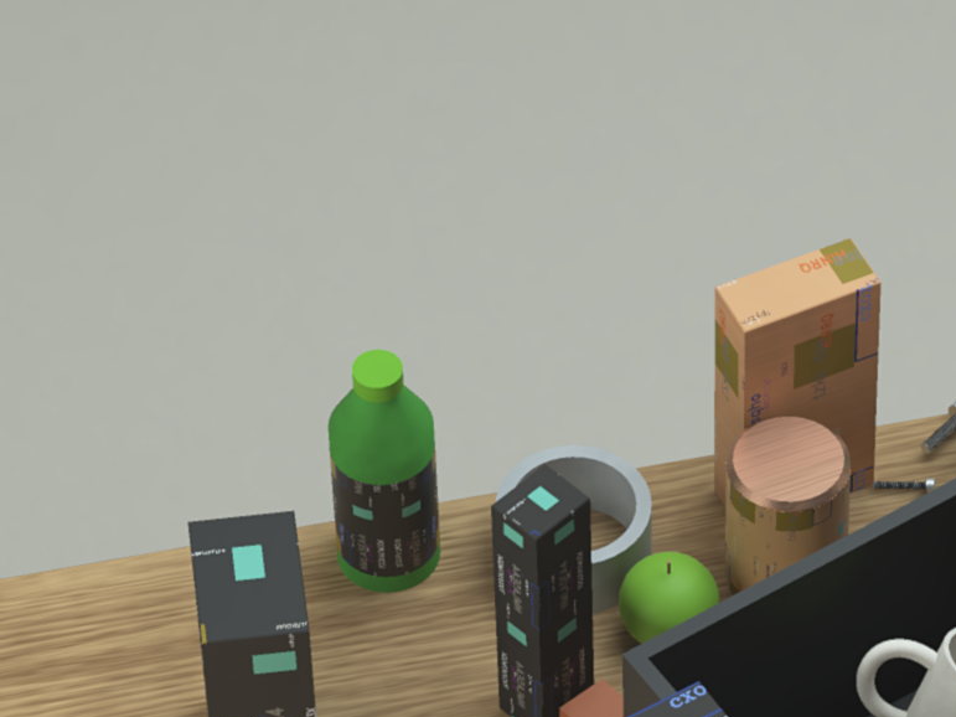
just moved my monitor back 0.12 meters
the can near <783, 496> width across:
0.07 meters
